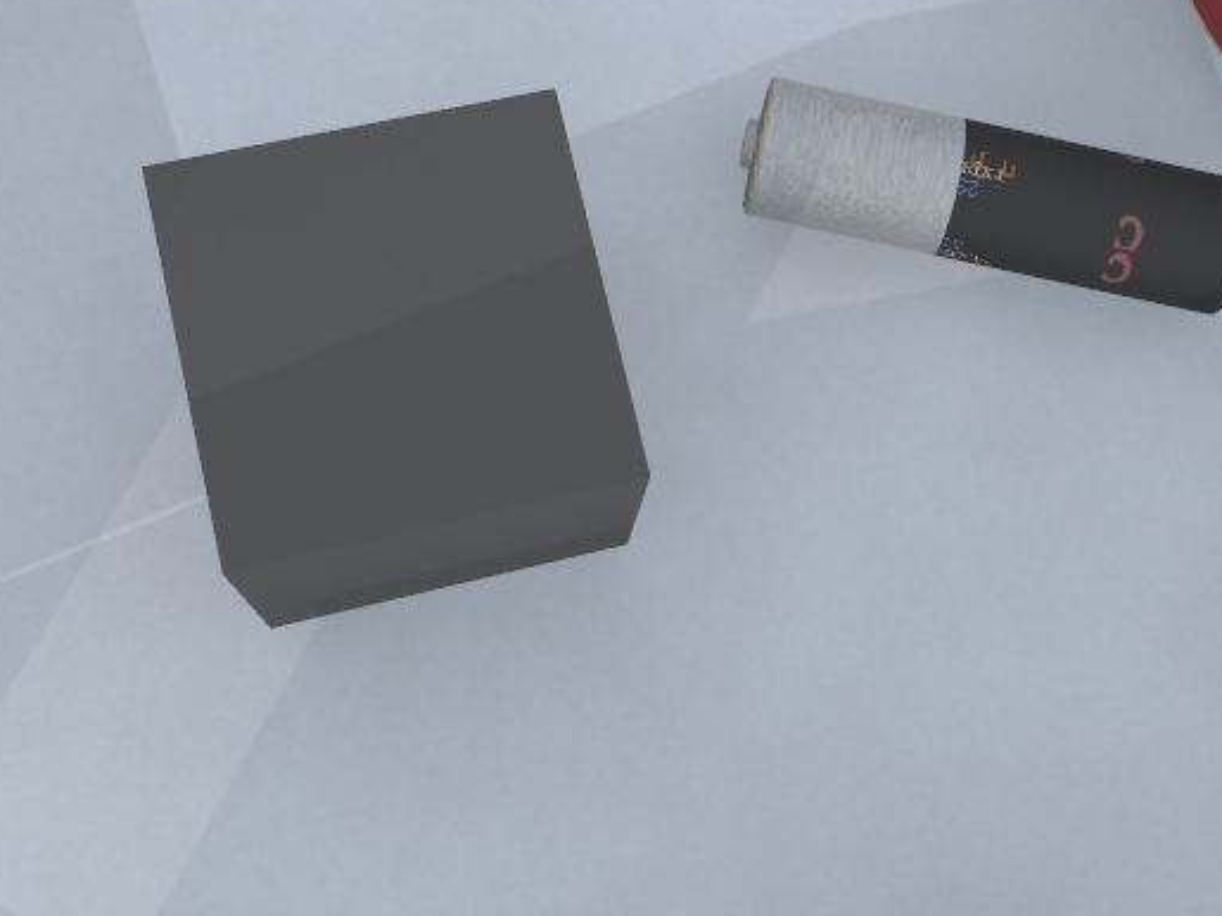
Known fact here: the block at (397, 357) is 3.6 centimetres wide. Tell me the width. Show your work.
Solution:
True size = 3.6 cm (as stated)
There's nothing to calculate: the width is 3.6 cm.
